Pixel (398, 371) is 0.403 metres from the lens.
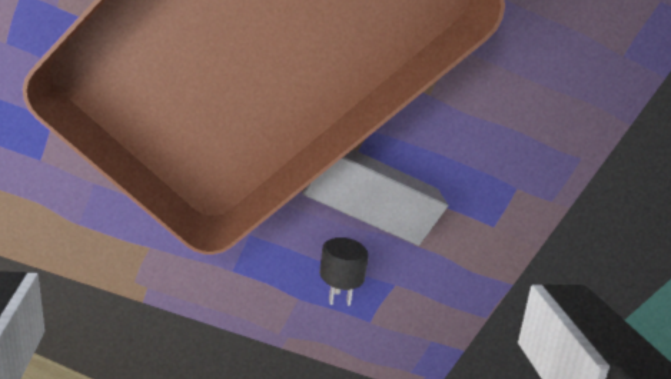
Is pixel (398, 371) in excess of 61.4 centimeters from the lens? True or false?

False

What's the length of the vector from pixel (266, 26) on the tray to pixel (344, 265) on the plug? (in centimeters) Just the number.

13.6

